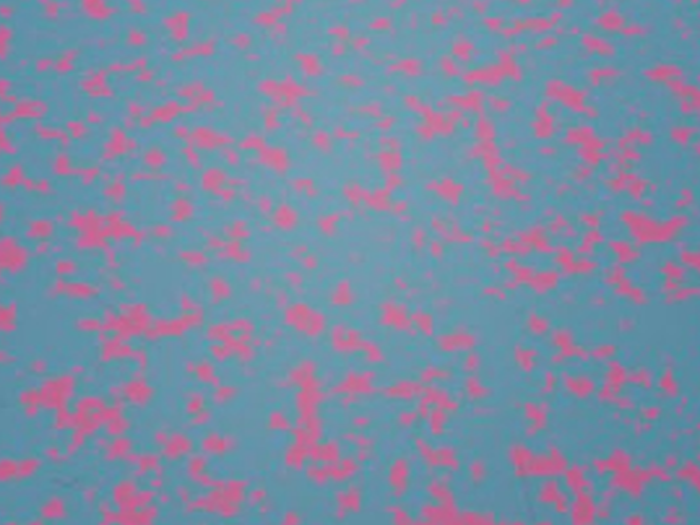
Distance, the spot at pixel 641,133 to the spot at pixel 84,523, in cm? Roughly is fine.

Approximately 11 cm

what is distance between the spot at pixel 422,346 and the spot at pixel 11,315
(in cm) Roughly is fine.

Approximately 5 cm

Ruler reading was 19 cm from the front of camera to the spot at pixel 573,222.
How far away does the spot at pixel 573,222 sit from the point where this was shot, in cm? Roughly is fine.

19 cm

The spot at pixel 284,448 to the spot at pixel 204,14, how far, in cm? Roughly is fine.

Approximately 9 cm

